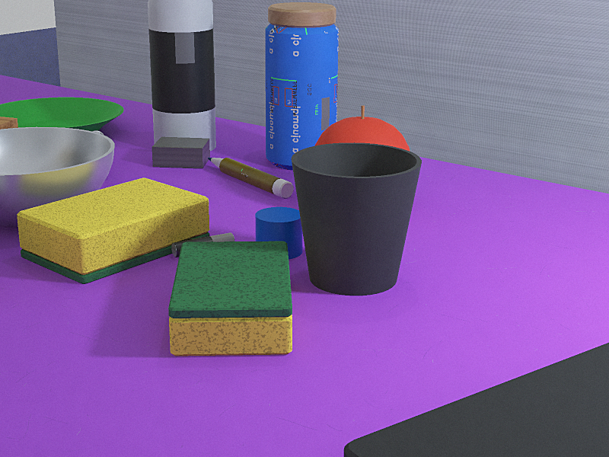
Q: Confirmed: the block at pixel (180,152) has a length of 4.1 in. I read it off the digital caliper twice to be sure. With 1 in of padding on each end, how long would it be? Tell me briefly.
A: It works out to 6.1 in.
